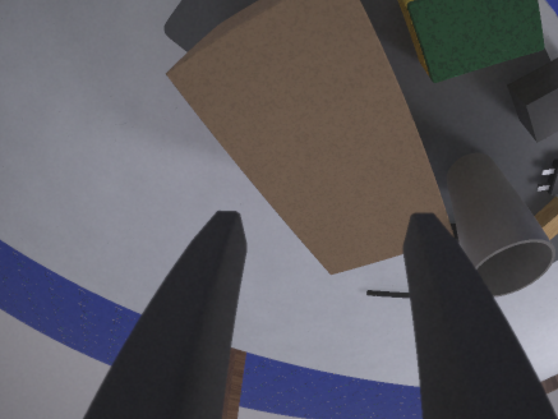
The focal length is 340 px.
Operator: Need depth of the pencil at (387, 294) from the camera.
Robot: 43.3 cm
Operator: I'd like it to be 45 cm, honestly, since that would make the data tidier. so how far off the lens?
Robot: 43.3 cm
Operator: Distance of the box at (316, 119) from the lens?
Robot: 15.9 cm
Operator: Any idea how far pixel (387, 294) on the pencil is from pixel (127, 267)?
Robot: 37.9 cm
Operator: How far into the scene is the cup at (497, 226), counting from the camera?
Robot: 19.8 cm
